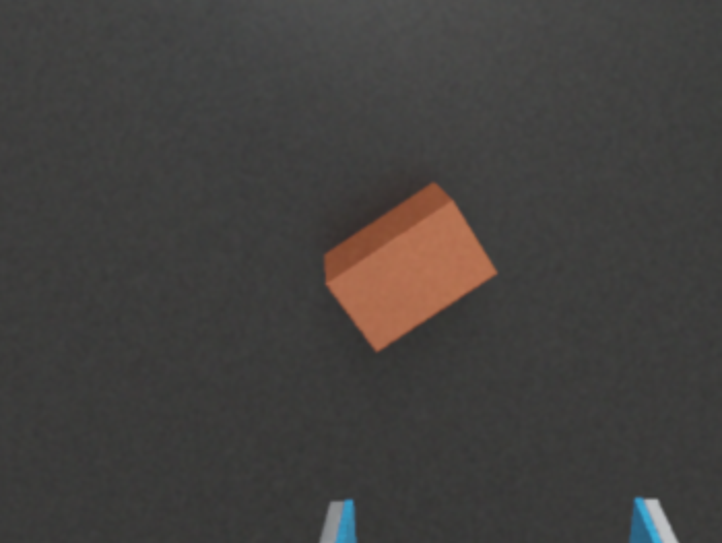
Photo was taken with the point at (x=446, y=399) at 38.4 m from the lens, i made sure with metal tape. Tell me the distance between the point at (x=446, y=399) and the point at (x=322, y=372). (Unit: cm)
Approximately 7.2 cm.

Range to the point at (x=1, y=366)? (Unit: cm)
Roughly 36.5 cm.

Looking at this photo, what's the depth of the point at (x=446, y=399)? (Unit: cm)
About 38.4 cm, going by the photo. Is 38.4 m a typo?

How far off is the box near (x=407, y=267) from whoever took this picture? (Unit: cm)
I'd say 30.7 cm.

